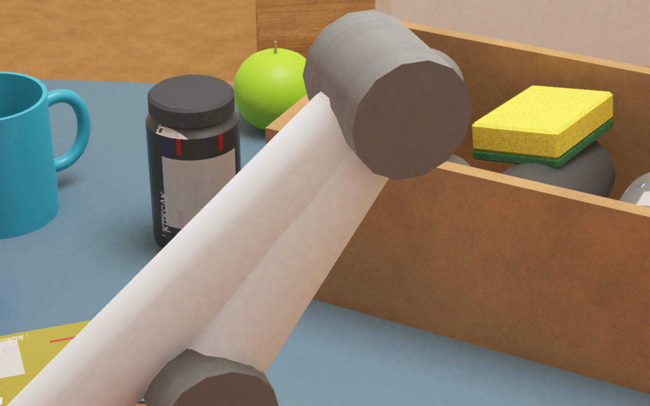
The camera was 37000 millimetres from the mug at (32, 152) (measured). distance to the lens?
Roughly 996 millimetres. The 37000 millimetres figure must have the wrong number or unit.
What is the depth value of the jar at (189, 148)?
About 939 millimetres from the camera.
